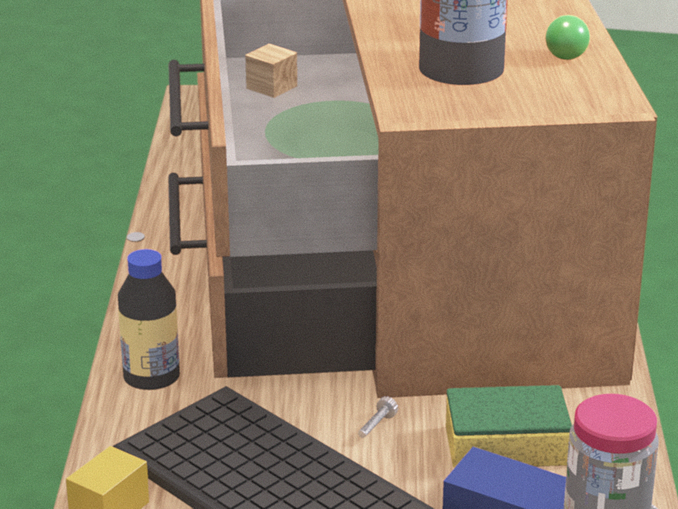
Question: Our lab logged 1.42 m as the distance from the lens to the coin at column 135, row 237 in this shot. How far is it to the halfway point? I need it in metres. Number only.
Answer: 0.71

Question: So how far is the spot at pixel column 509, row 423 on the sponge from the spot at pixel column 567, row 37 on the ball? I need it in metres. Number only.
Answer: 0.27

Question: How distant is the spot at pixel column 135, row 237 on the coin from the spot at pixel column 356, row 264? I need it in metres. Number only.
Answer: 0.19

